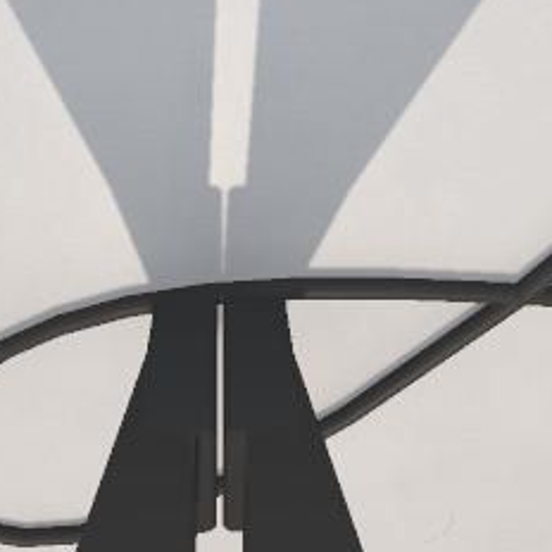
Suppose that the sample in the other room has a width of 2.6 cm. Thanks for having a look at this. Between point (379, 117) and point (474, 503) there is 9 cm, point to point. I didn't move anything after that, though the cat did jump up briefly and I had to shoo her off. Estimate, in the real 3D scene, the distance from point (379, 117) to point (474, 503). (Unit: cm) 9
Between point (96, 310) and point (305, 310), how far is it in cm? 3
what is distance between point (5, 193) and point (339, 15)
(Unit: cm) 5
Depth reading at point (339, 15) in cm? 7
